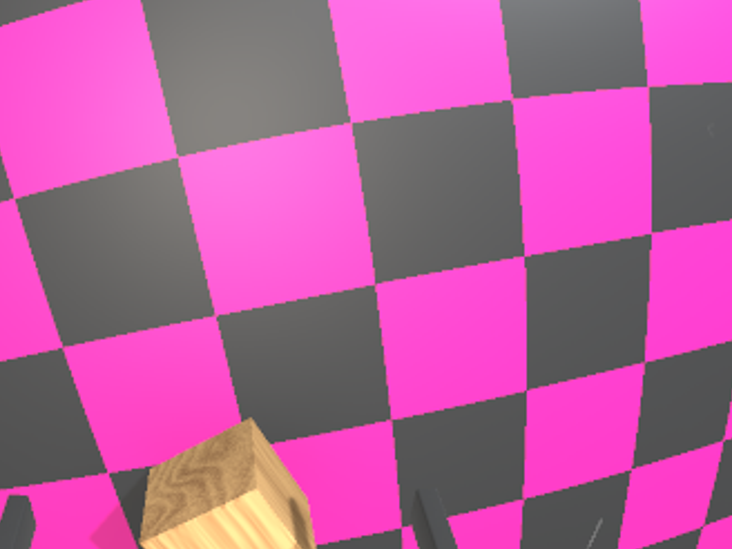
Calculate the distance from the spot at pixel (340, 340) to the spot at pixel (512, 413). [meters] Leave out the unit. 0.065
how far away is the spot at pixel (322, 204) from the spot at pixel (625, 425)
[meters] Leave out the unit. 0.135
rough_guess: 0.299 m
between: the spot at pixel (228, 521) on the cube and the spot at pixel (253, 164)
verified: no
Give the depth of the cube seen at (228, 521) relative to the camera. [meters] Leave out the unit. 0.163
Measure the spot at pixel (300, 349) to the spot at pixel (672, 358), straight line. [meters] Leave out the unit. 0.131
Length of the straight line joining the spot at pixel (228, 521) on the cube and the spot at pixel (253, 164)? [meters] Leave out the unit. 0.093
